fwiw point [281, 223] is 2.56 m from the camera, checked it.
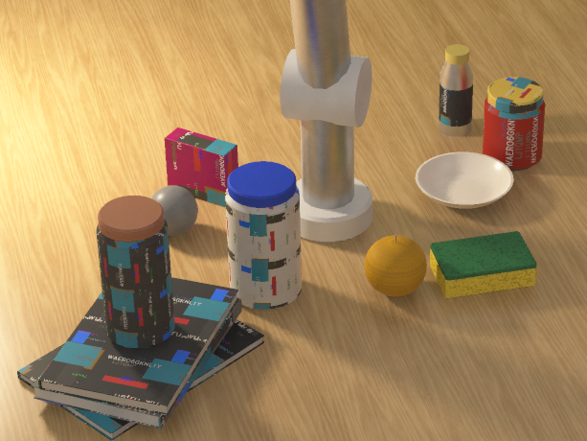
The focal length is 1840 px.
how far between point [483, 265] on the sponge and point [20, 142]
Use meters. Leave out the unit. 0.85
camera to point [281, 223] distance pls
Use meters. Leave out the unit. 2.56
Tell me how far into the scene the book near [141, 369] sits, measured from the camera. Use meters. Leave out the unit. 2.46
